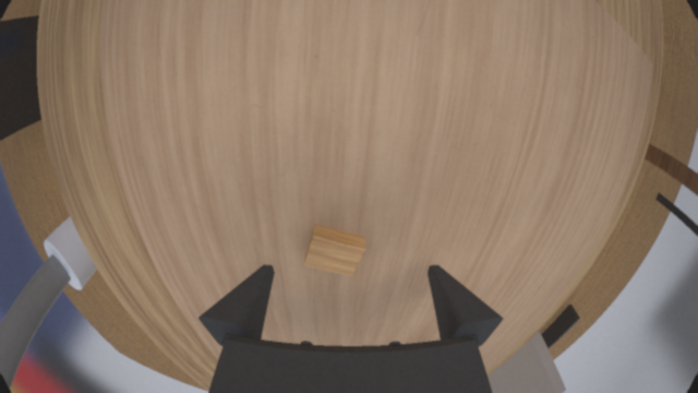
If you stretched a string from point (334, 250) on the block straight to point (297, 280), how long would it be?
4.8 centimetres.
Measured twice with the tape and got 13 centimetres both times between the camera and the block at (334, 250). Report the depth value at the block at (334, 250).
13 centimetres.
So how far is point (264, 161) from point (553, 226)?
21 centimetres.
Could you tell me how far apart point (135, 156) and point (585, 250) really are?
39.4 centimetres.
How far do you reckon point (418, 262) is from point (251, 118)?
13.2 centimetres.
